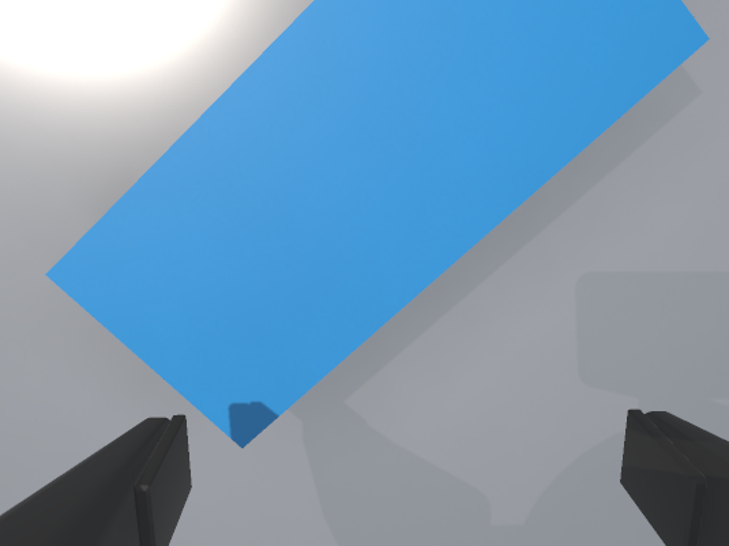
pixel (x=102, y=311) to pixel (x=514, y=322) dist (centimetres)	10
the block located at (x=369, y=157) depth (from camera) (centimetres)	12.1
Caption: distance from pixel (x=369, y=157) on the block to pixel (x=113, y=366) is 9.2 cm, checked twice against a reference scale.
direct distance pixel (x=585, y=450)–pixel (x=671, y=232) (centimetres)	6.4
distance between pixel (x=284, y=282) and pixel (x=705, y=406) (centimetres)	12.4
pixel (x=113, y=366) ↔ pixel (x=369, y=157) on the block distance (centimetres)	9.2
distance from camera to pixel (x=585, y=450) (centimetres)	17.8
